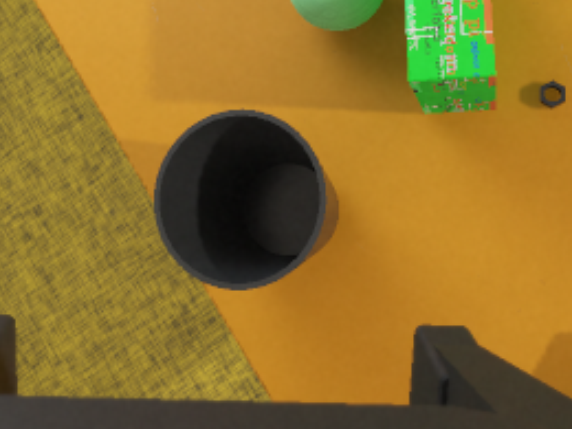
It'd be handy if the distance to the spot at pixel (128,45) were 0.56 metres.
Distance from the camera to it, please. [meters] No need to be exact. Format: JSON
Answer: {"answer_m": 0.53}
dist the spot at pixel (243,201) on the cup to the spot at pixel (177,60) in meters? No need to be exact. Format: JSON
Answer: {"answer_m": 0.1}
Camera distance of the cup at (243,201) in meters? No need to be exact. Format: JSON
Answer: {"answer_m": 0.5}
